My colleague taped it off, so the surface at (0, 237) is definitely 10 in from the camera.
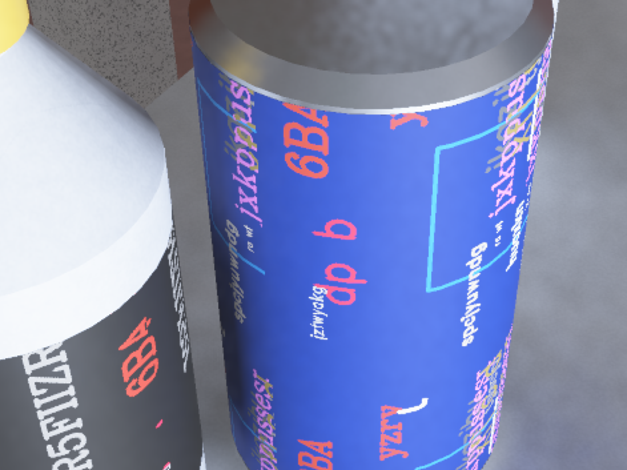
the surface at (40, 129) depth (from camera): 10 in
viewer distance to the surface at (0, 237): 10 in
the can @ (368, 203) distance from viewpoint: 11 in
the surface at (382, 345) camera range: 12 in
